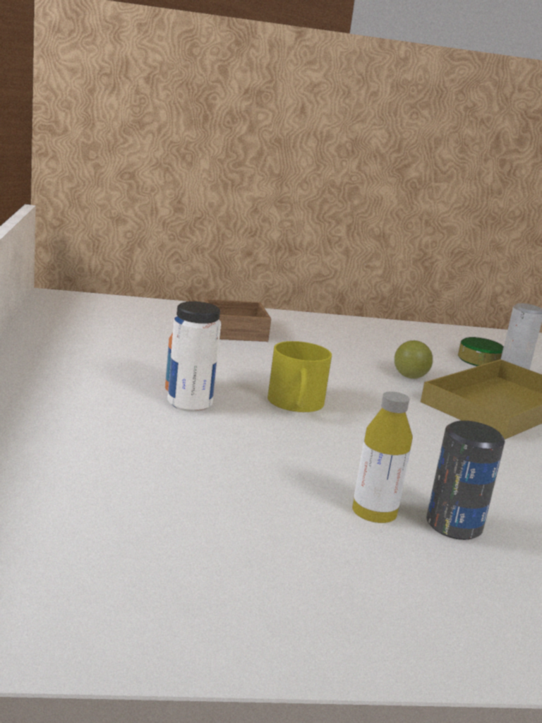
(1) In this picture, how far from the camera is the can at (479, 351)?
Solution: 57.9 inches.
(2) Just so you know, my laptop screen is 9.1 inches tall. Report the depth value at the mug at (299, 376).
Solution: 45.8 inches.
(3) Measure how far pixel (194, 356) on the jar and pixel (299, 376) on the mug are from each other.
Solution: 6.4 inches.
